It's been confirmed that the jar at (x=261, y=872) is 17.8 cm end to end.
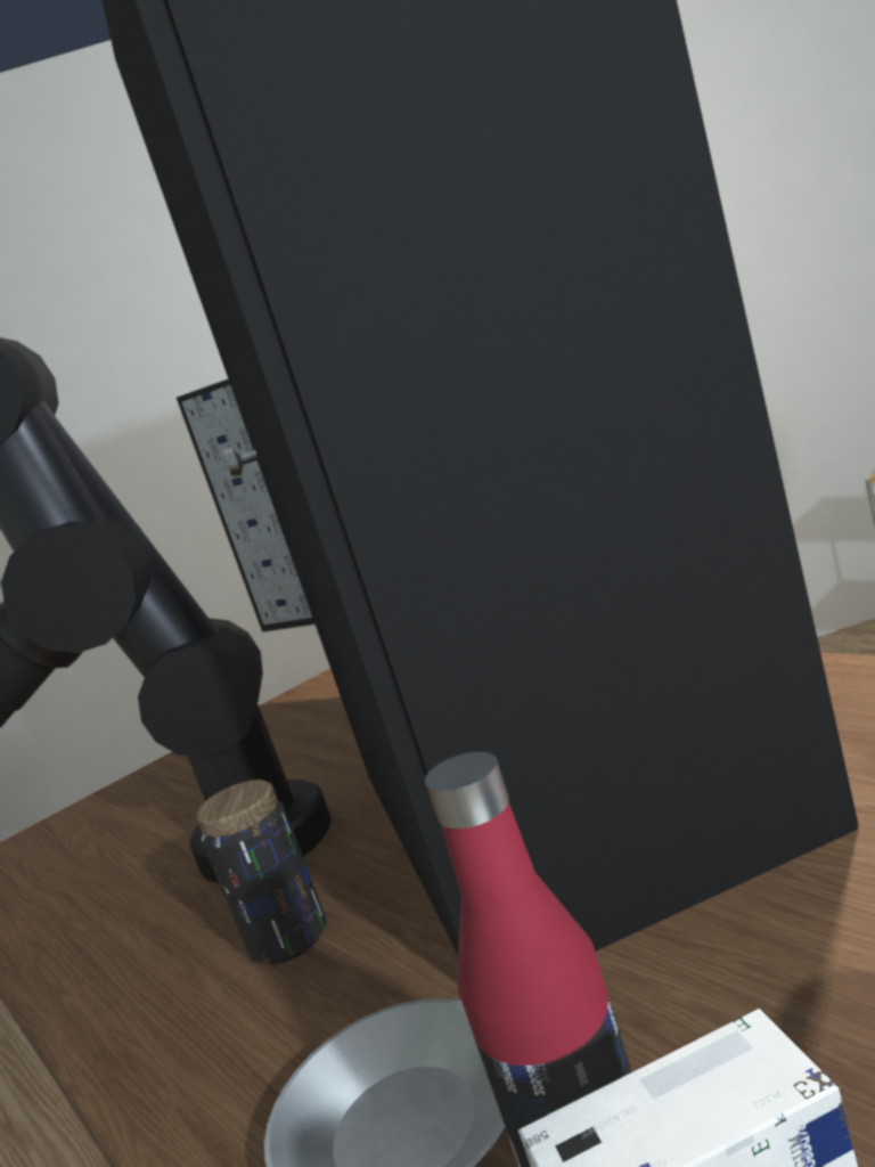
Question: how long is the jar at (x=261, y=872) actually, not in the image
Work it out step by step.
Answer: Physical size ≈ 17.8 cm (your figure)
There's nothing to calculate: the length is 17.8 cm.
